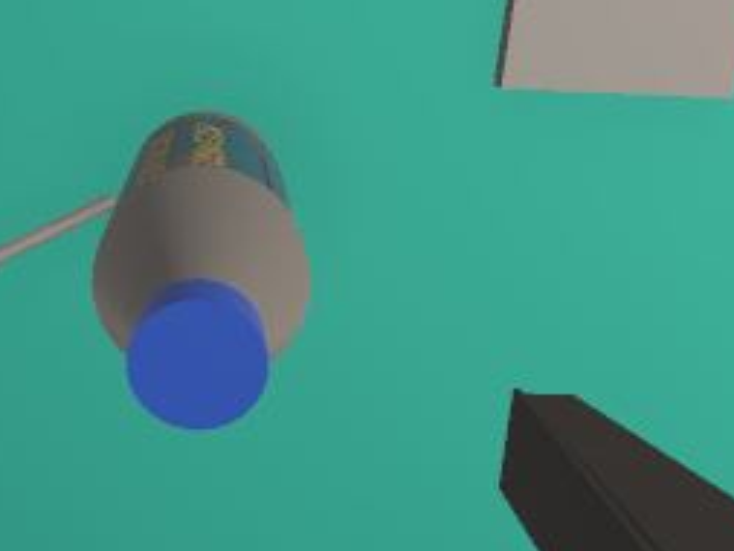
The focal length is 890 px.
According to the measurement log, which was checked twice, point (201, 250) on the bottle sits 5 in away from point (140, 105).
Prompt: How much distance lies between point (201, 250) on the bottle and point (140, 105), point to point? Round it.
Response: No need to estimate: it's 5 in.

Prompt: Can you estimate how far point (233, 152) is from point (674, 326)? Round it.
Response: It comes to 7 in.

